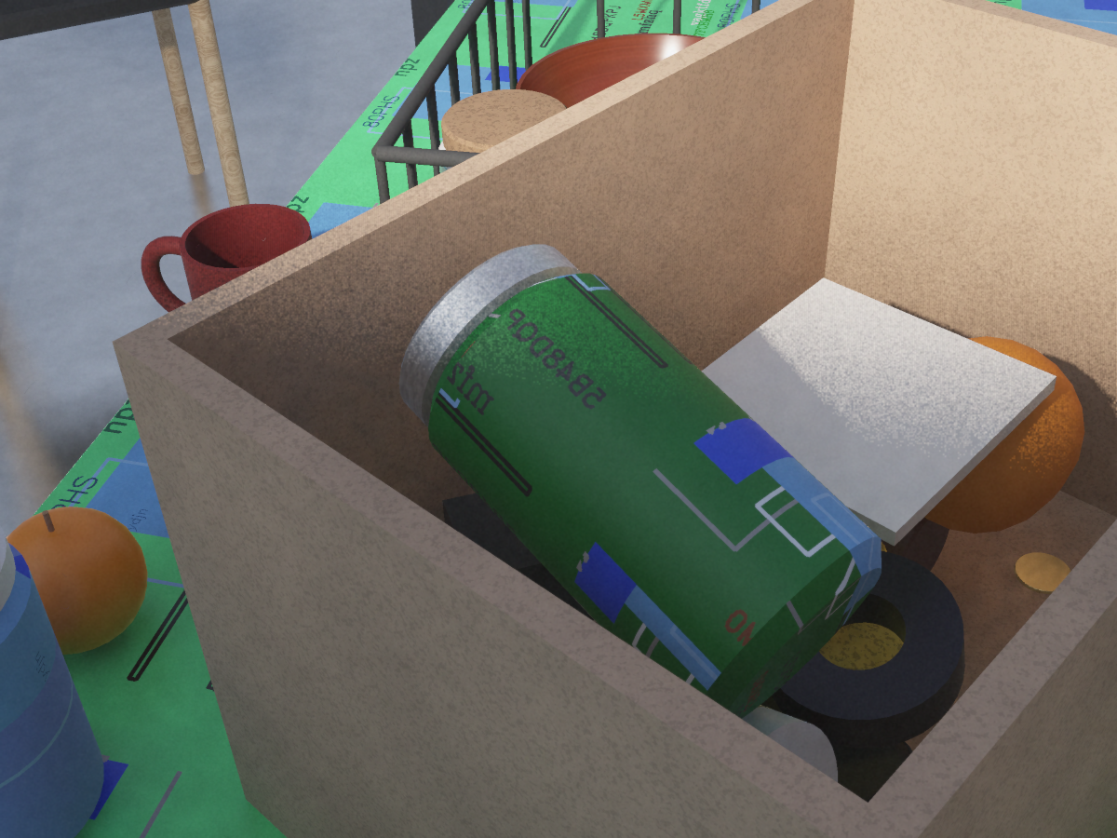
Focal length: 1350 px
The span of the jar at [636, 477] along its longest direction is 15 cm.
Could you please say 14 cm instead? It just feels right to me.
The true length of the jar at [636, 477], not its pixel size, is 15 cm.
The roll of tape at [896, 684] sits 45 cm from the camera.
